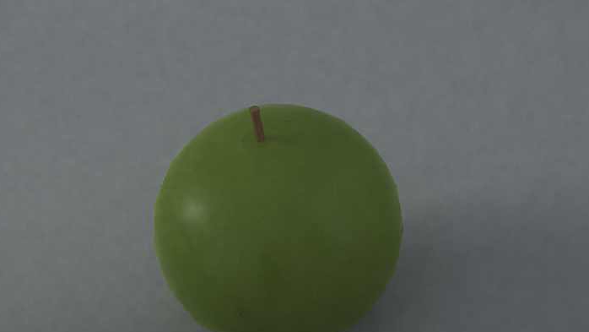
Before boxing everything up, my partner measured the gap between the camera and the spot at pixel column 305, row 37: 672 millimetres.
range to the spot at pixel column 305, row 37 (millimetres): 672
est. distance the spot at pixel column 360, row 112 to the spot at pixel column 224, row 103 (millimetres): 63
